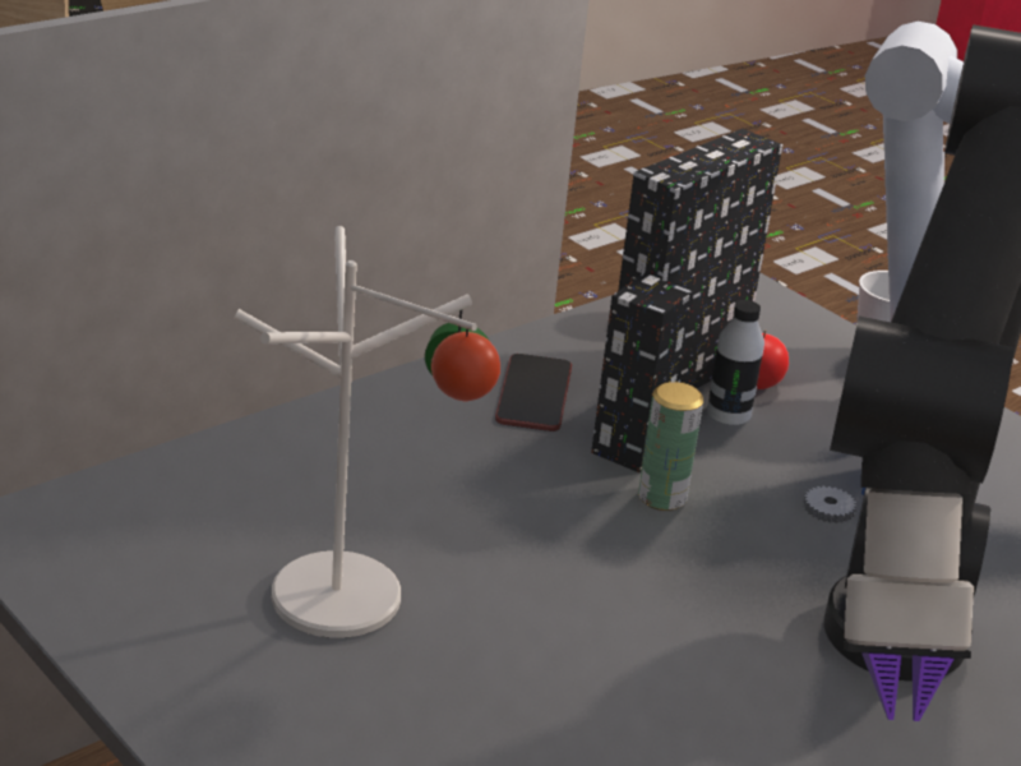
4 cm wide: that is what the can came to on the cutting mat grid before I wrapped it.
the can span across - 4 cm
